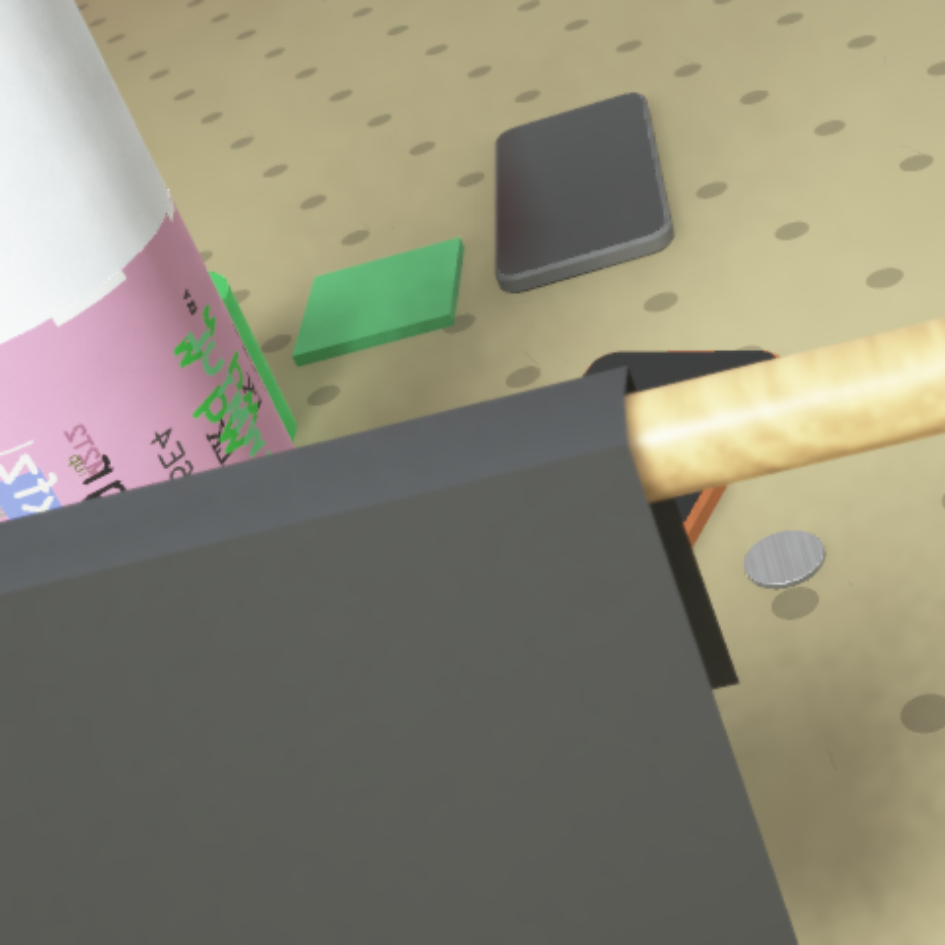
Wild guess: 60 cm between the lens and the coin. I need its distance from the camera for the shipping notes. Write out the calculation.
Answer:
Actual size: about 2.2 cm
Edge pixels: (745, 559), (823, 559)
Size in the image = 823 - 745 = 78 px
Focal length: about 1650 px
Depth = focal length * actual size / size in the image = 1650 * 2.2 / 78 = 46.5 cm
